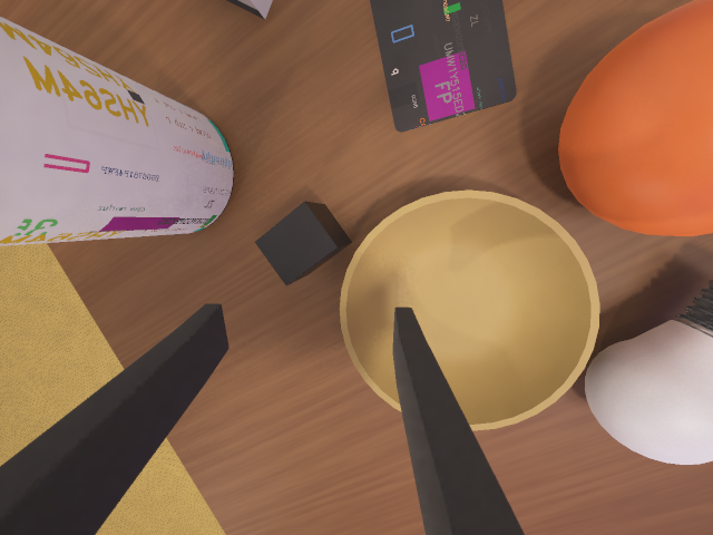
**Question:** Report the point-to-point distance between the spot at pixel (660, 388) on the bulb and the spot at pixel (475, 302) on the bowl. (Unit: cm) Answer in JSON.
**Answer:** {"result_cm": 6.9}

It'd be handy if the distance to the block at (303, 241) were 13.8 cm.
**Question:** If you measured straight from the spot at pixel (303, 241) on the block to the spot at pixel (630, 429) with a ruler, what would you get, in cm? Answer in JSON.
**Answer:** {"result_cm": 14.3}

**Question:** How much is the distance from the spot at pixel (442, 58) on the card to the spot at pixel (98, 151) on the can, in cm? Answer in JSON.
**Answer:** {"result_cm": 13.8}

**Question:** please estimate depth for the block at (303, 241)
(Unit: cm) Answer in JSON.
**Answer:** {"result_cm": 13.6}

